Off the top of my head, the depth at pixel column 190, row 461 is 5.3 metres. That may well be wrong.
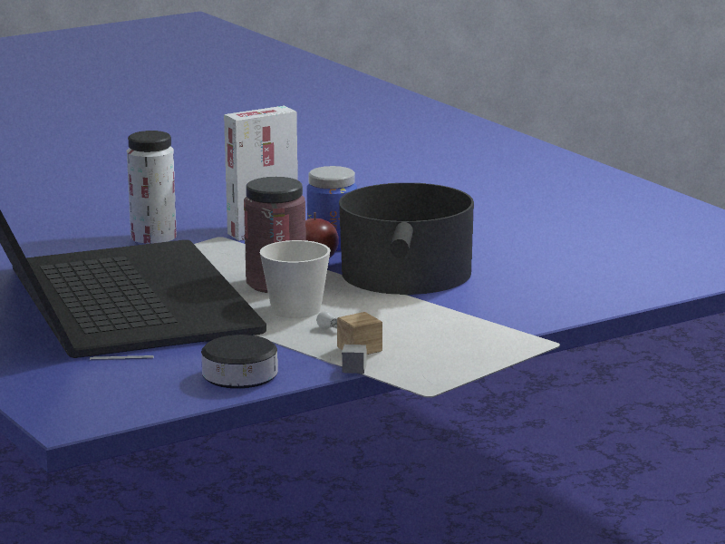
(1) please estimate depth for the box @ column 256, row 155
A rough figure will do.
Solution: 2.9 metres
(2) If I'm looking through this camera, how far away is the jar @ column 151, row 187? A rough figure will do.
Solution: 2.9 metres
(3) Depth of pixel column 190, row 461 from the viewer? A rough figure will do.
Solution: 3.8 metres
